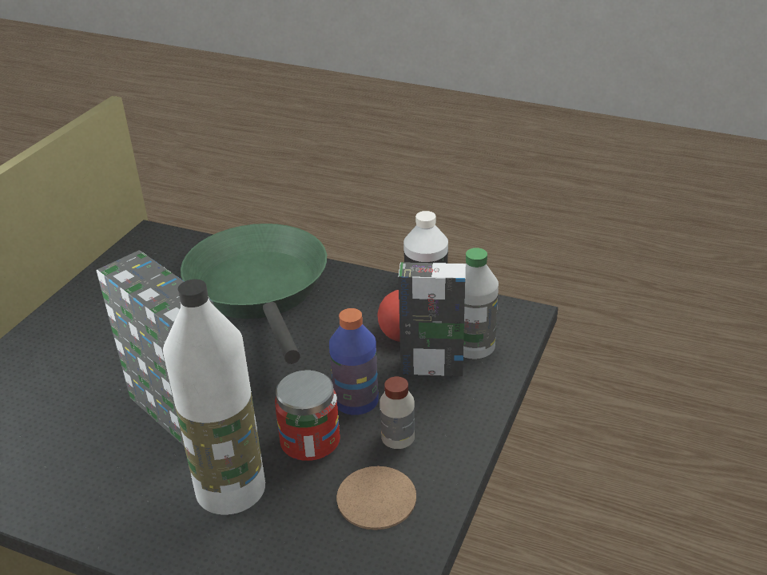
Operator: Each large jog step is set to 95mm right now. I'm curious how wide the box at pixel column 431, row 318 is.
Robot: 88mm
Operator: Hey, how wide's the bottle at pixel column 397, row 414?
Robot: 44mm
